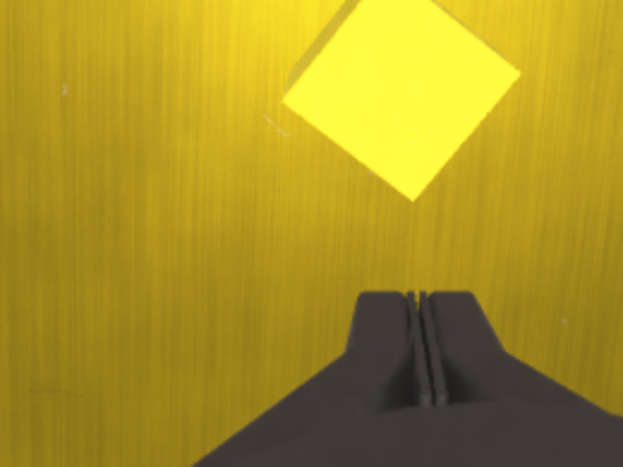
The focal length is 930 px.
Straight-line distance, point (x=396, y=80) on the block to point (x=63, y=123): 0.103 m.
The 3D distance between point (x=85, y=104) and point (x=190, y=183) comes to 0.037 m.
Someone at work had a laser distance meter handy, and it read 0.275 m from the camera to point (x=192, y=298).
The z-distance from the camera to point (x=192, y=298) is 0.275 m.
